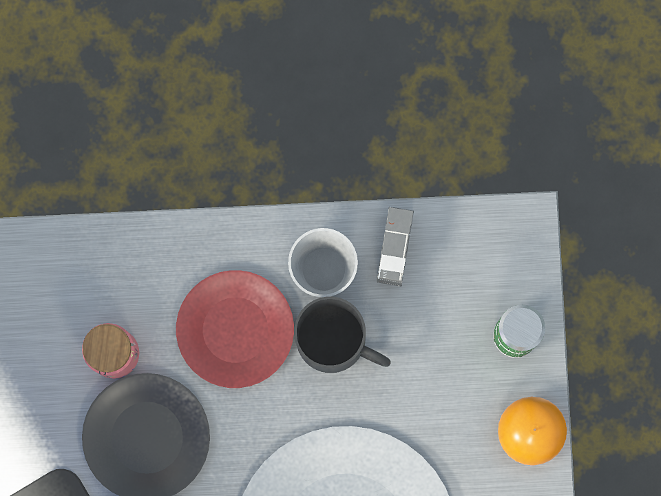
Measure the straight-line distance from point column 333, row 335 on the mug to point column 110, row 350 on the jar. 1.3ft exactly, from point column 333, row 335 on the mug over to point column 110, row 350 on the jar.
1.3ft

